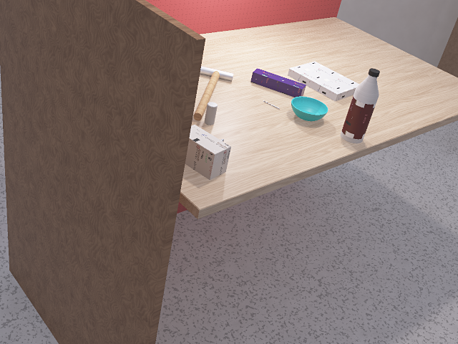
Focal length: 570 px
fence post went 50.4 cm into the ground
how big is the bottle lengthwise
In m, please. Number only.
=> 0.23
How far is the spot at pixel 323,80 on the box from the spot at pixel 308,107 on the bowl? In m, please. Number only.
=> 0.21
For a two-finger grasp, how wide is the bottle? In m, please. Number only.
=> 0.06
